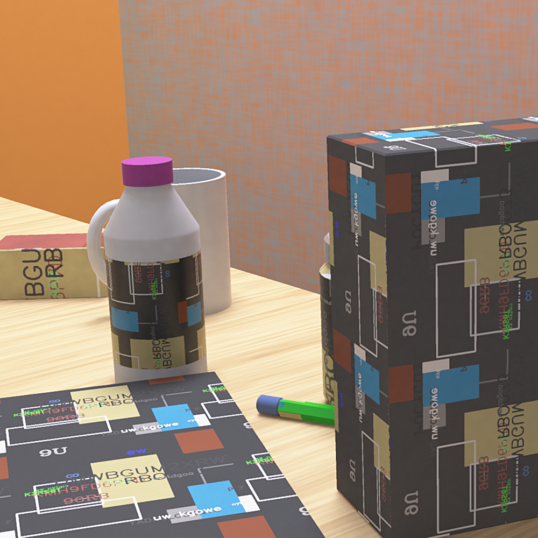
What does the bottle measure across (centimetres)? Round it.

Approximately 6 cm

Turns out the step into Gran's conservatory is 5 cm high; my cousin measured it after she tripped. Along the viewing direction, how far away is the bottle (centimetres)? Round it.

Approximately 68 cm

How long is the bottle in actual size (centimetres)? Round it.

Approximately 13 cm

